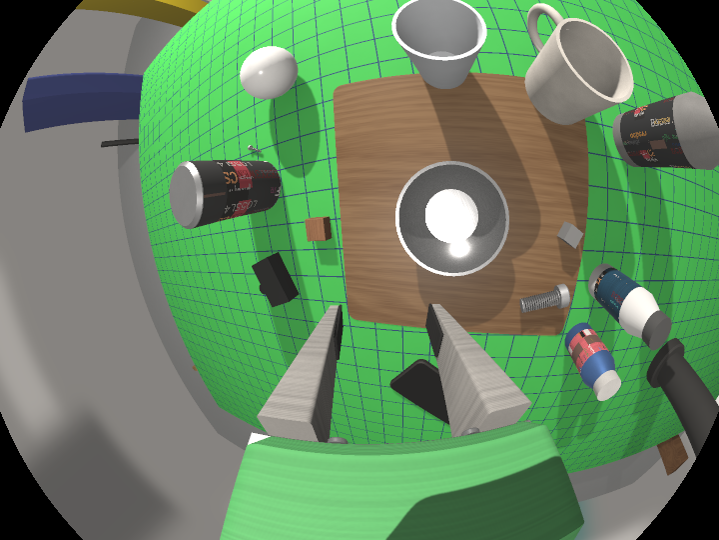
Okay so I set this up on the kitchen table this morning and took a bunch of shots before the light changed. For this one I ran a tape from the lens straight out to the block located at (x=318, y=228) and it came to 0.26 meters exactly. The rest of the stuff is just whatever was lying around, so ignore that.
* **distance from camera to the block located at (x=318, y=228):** 0.26 meters
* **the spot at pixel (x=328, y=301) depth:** 0.31 meters
